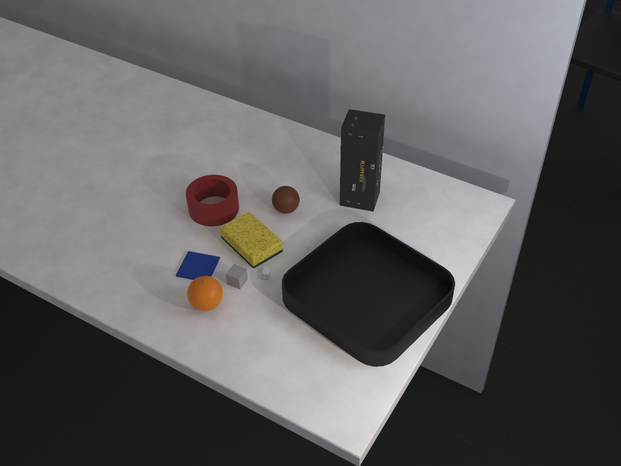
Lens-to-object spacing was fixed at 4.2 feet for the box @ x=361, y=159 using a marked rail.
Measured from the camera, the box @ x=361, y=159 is 4.2 feet away.
